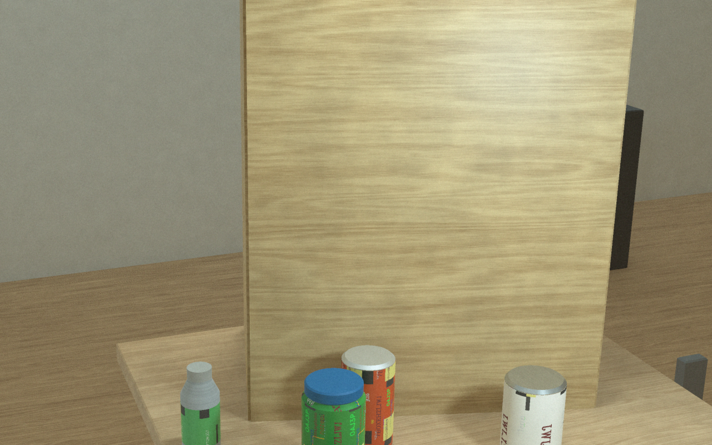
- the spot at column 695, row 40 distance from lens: 4.71 m
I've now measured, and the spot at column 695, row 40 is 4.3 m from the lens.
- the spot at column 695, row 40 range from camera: 4.3 m
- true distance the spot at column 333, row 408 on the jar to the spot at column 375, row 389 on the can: 0.092 m
